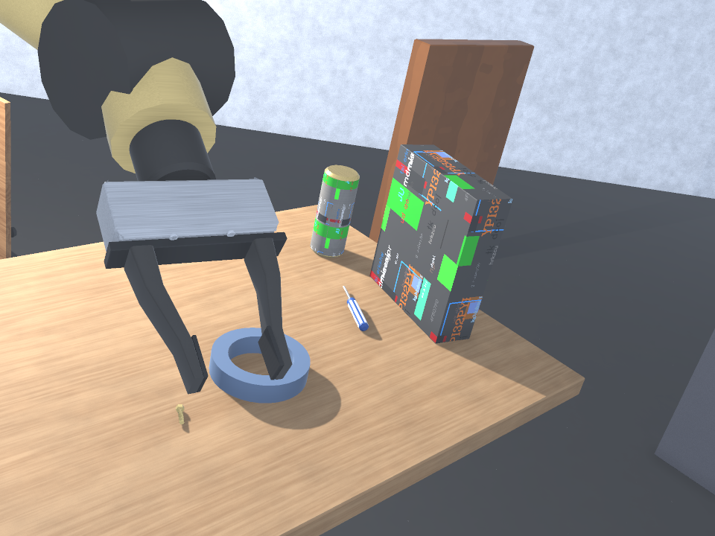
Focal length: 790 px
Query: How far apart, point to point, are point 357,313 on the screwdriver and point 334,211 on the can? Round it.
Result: 19 cm
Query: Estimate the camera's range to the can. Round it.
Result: 116 cm
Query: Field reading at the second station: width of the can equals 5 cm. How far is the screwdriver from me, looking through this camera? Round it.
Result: 103 cm
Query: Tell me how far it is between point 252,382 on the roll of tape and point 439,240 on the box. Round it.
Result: 31 cm
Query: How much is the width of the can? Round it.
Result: 5 cm
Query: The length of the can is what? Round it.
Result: 14 cm
